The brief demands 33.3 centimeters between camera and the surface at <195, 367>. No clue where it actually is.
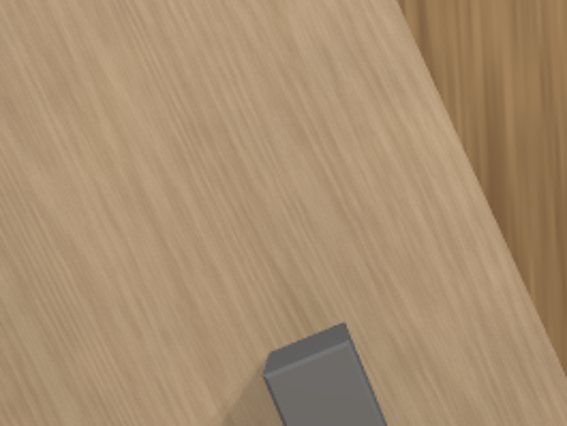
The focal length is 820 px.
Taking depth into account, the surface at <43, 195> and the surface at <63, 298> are 3.6 centimeters apart.
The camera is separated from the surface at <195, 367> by 28.8 centimeters.
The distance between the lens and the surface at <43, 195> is 28.9 centimeters.
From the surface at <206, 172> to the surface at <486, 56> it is 10.4 centimeters.
